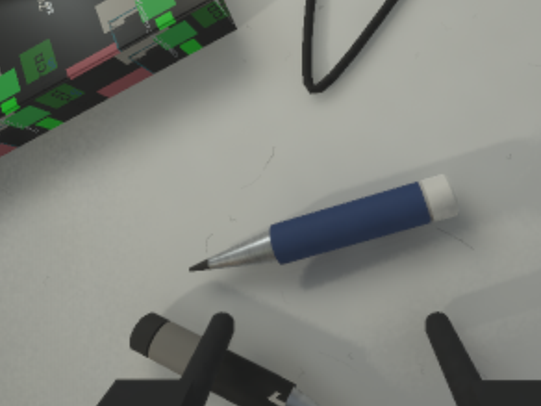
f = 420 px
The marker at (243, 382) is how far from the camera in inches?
5.5 inches.
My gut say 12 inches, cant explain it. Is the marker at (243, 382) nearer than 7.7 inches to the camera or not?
Yes.
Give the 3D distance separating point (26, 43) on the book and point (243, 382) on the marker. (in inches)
5.7 inches.
